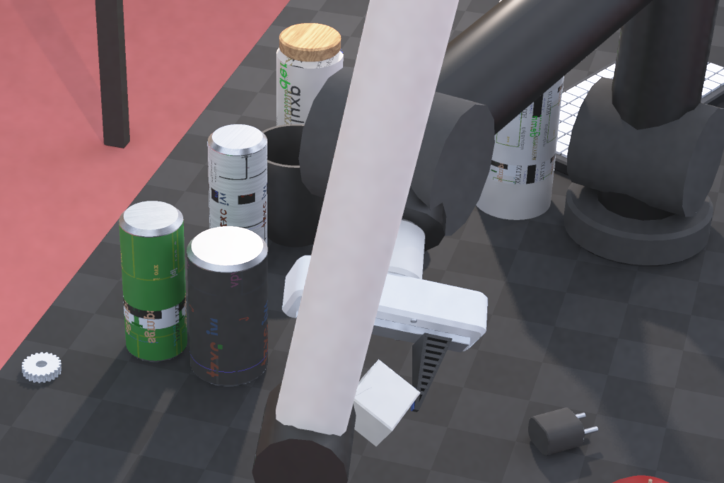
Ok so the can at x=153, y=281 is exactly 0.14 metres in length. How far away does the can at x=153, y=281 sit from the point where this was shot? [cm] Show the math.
True size = 14.0 cm (as stated)
Opposite edges: (150, 201), (155, 361)
Size in the image = √((155 − 150)² + (361 − 201)²) = 160 px
Focal length ≈ 1690 px
Distance = focal length × true size ÷ size in the image = 1690 × 14.0 ÷ 160 = 147.9 cm
